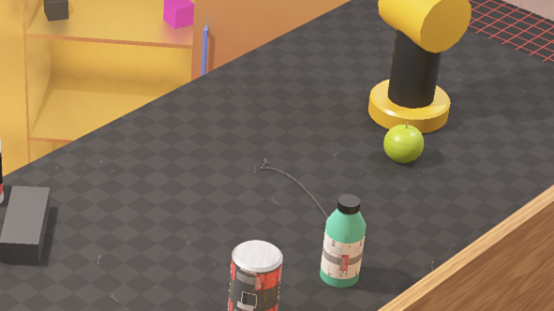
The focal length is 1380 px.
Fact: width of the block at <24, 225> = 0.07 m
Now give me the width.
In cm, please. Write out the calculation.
Physical size ≈ 7.0 cm, as given
No estimate is needed, so the answer is 7.0 cm.
